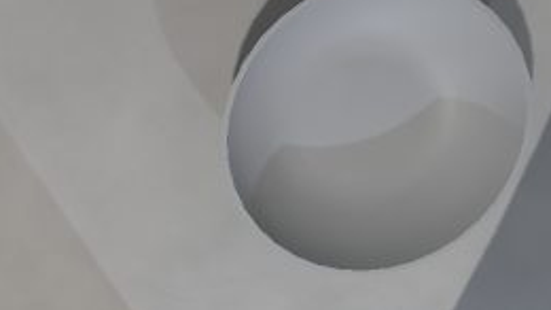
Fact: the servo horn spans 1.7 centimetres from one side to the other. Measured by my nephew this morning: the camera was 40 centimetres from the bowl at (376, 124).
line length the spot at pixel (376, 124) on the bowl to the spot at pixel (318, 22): 6.1 centimetres
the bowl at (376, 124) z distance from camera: 40 centimetres
